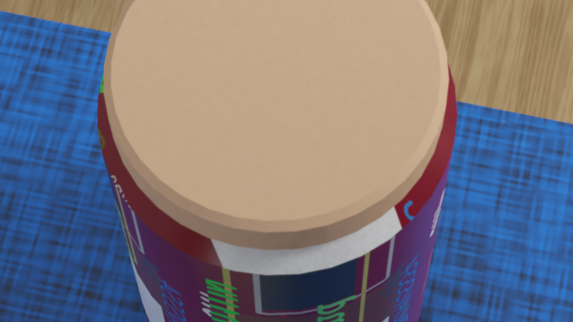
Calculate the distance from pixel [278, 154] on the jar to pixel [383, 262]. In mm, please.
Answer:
45
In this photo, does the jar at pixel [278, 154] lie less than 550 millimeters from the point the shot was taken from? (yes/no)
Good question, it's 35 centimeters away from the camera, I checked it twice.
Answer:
yes
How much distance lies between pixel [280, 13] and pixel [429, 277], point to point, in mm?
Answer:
151
